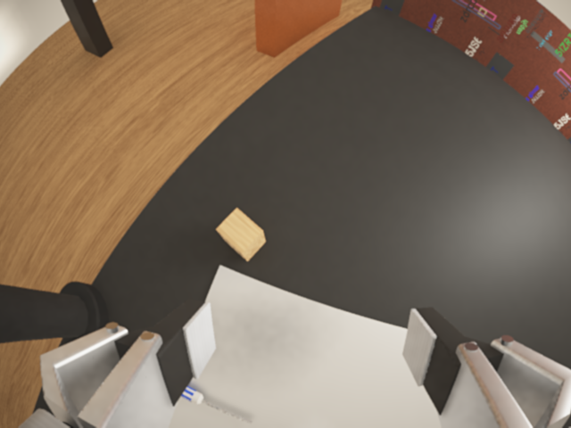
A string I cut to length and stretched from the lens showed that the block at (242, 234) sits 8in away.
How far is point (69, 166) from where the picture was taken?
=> 36.1in
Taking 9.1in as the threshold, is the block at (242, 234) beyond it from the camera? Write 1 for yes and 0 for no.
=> 0
